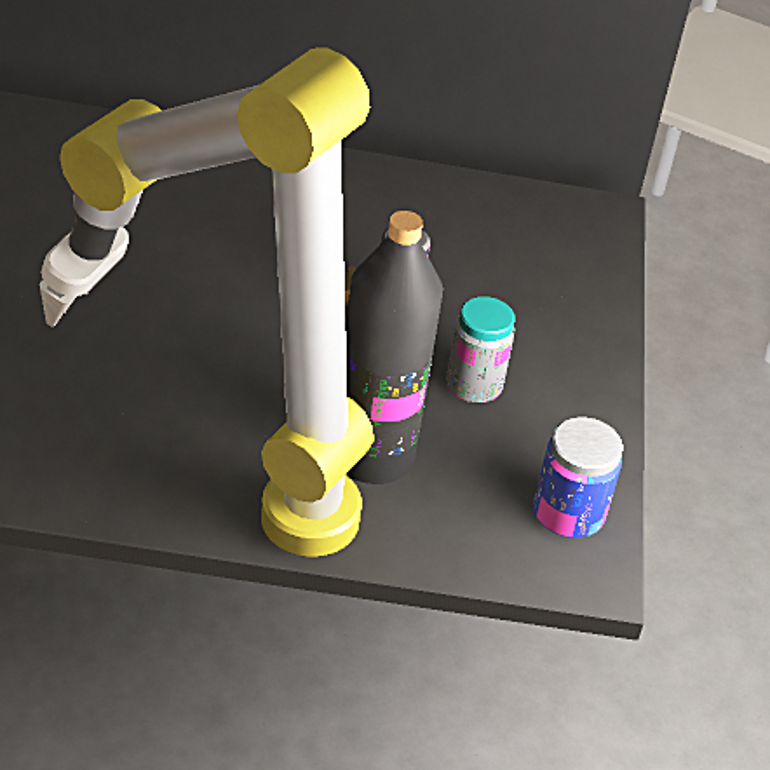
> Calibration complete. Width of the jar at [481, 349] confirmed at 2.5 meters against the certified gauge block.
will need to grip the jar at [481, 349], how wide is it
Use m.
Roughly 0.06 meters. The 2.5 meters figure must have the wrong number or unit.
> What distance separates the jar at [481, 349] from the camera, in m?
~1.7 meters.
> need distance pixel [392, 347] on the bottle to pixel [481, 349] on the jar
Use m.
~0.2 meters.
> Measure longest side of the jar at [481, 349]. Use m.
~0.12 meters.
